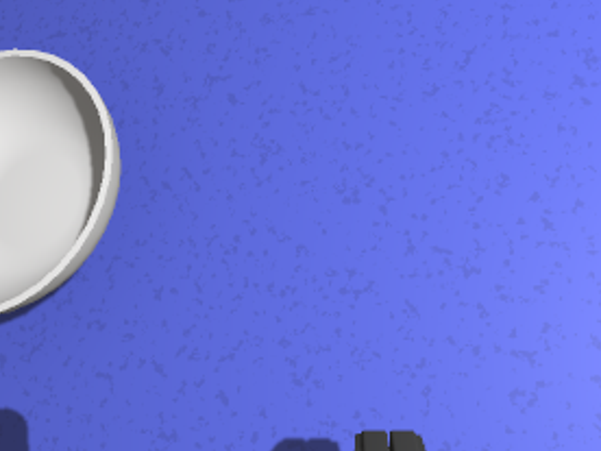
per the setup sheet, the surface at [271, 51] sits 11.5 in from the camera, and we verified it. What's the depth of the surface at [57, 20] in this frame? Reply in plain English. Along the camera's viewing axis, the surface at [57, 20] is 13.2 in out.
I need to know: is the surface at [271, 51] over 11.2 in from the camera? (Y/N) Y
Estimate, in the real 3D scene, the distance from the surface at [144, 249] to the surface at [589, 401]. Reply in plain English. The distance from the surface at [144, 249] to the surface at [589, 401] is 7.5 in.
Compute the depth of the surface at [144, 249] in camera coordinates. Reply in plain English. The distance from the camera to the surface at [144, 249] is 11.1 in.
